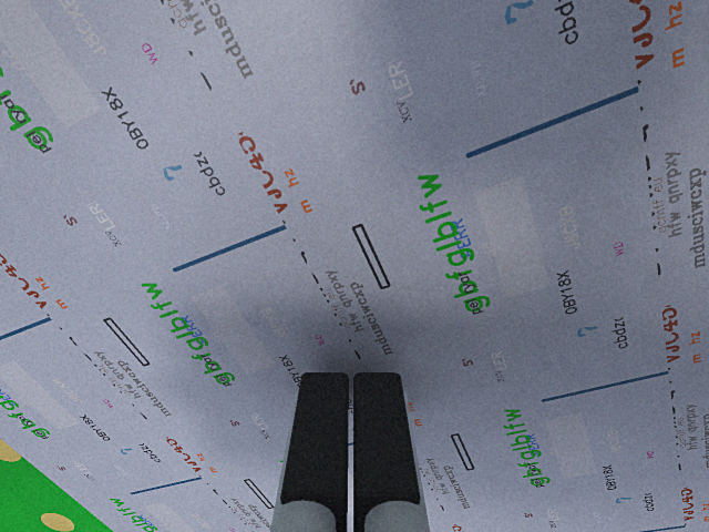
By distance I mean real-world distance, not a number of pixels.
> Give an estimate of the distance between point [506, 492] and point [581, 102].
approximately 103 mm
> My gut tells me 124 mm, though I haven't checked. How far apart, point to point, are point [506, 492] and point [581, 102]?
approximately 103 mm
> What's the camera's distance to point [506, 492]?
approximately 116 mm
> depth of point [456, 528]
approximately 126 mm
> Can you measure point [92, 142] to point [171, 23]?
approximately 26 mm
